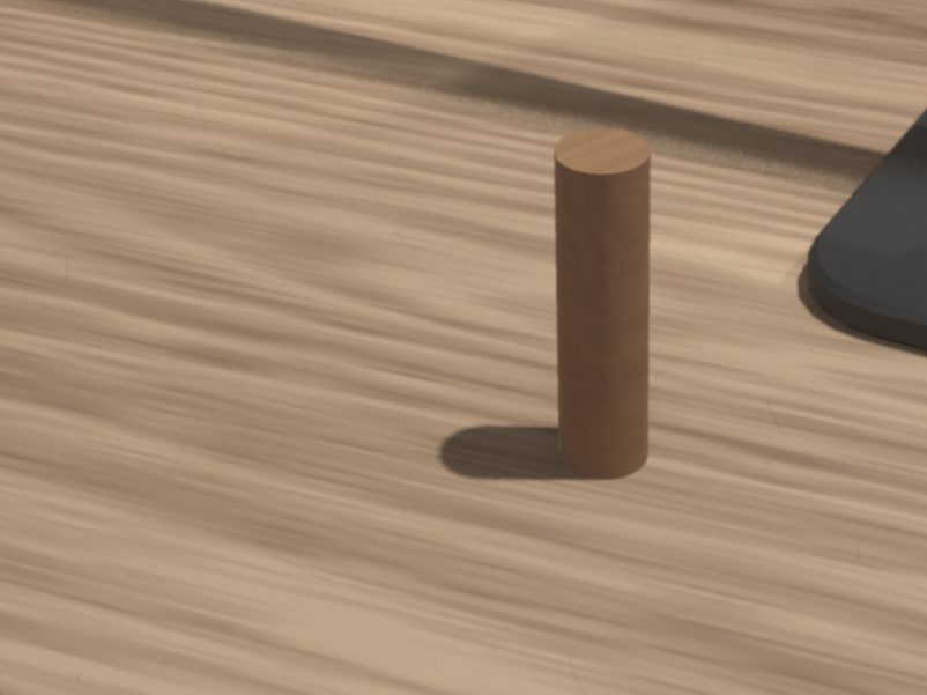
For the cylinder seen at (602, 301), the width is 0.019 m.
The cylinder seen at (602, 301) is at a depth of 0.476 m.
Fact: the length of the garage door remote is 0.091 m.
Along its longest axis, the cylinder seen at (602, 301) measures 0.076 m.
